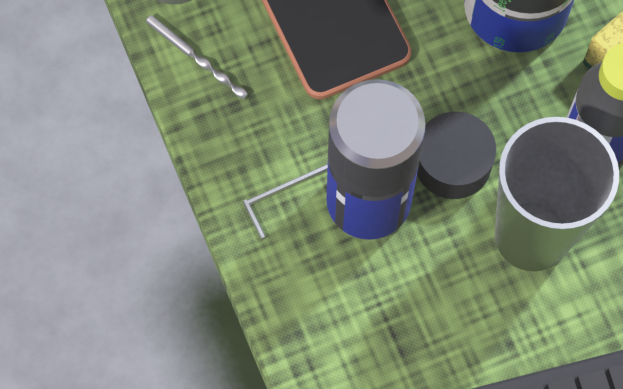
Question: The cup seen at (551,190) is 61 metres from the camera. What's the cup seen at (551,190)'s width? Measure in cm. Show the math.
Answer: 61 metres can't be right, so I'll go by the picture.
Depth: about 88.7 cm
Endpoints: (502, 151), (588, 228)
Apparent size = sqrt((588 - 502)^2 + (228 - 151)^2) = 115 px
Focal length: about 1590 px
True size = depth * apparent size / focal length = 88.7 * 115 / 1590 = 6.4 cm
